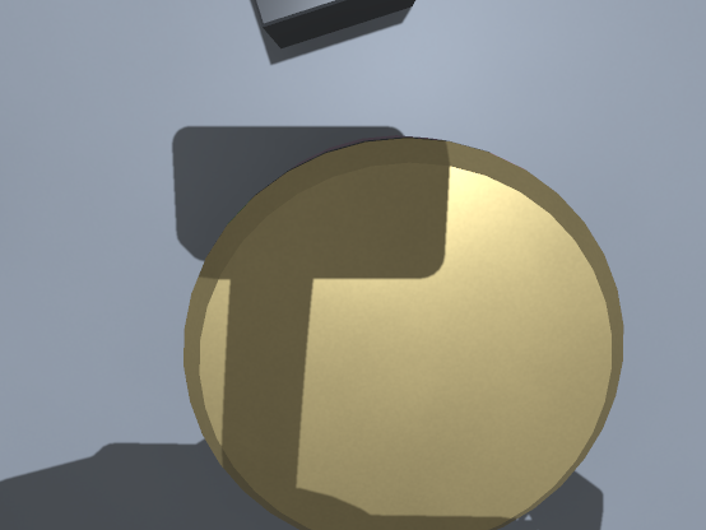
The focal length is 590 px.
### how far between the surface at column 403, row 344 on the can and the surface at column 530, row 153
2.3 inches

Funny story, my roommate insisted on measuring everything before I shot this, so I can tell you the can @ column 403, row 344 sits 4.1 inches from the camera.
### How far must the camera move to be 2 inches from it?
2.1 inches

